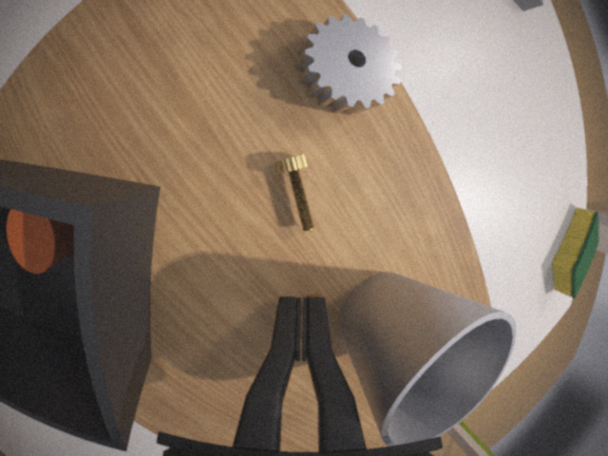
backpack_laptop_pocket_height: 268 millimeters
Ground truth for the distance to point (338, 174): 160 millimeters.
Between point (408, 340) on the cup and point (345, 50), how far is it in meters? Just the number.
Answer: 0.148
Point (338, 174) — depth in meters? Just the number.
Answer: 0.16
